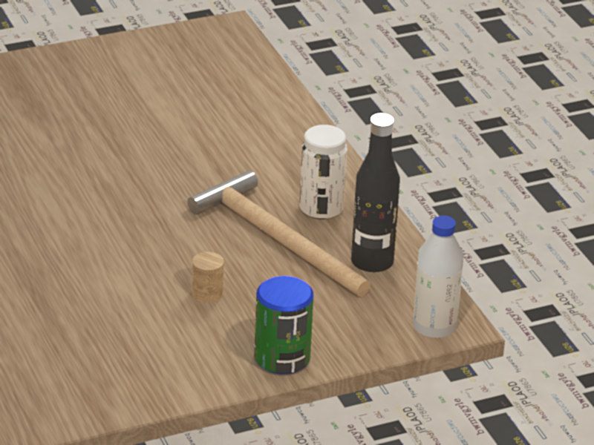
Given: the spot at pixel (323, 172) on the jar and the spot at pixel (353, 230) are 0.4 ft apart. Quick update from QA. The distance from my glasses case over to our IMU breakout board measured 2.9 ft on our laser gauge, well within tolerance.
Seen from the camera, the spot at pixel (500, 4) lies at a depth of 20.5 ft.
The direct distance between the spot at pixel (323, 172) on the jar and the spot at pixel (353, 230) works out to 0.4 ft.
